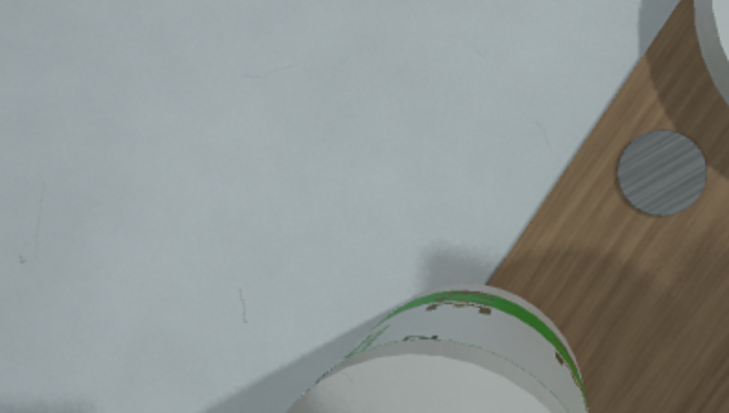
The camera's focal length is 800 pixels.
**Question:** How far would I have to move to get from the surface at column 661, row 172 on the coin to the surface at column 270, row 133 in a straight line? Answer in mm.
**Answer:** 121 millimeters.

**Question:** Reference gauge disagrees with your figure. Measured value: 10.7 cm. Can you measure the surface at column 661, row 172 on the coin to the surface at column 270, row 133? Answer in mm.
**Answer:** 107 millimeters.

